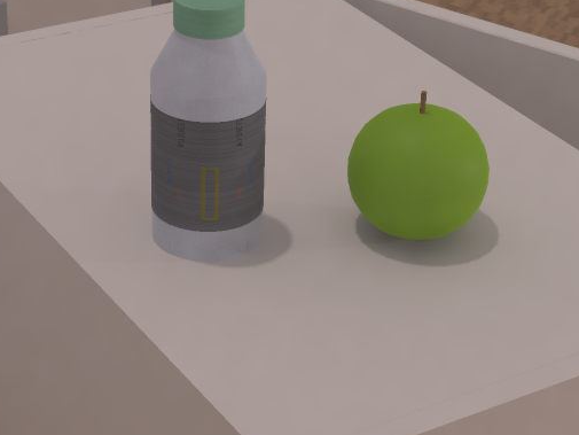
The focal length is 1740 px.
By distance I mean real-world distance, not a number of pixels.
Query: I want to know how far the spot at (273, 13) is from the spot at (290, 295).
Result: Roughly 12 inches in a straight line.
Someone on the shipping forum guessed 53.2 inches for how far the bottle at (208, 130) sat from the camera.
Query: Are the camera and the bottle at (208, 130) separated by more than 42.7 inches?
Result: no
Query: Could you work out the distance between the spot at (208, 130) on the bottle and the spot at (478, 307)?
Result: It's about 5.4 inches.
